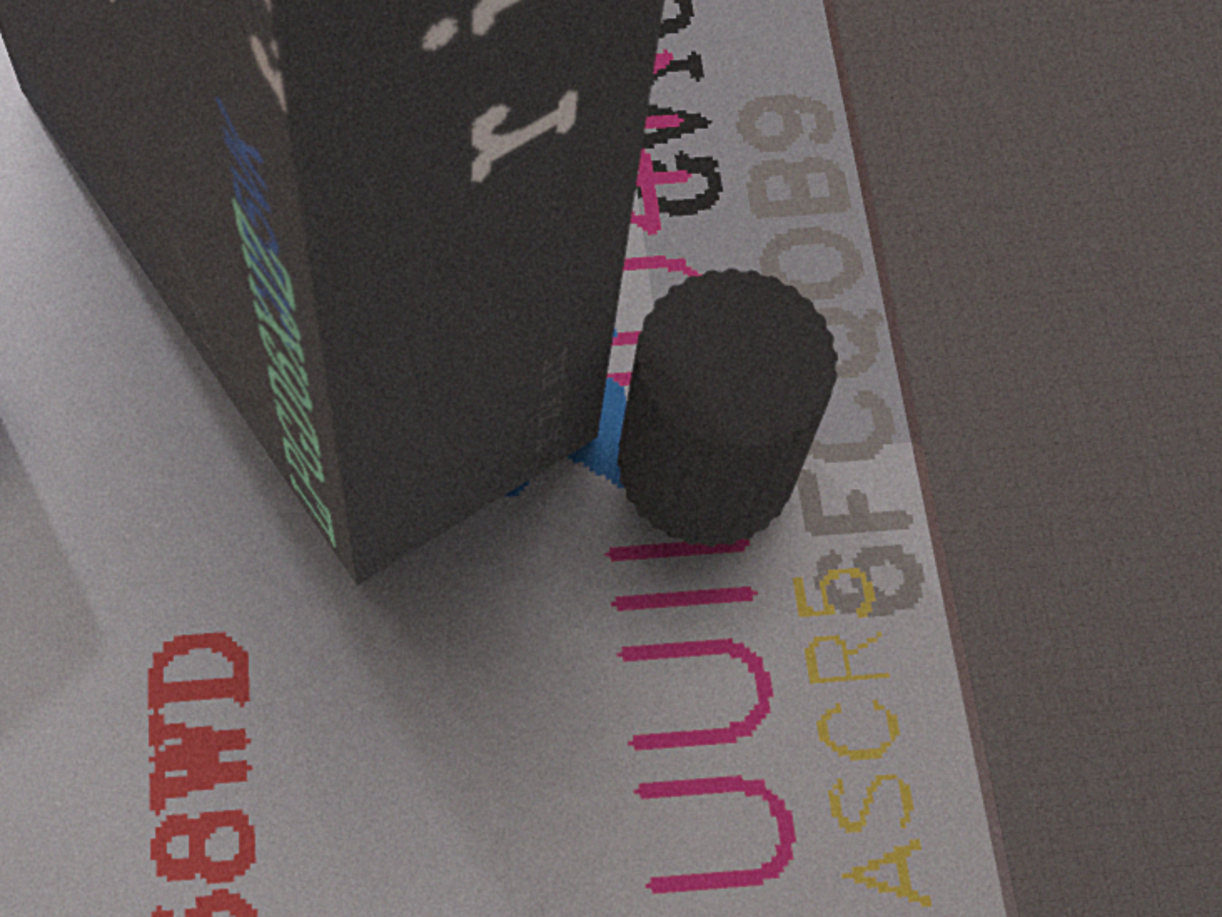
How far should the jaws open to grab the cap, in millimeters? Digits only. 22
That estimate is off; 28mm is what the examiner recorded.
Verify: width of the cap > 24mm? Yep.
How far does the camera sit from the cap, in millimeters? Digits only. 281
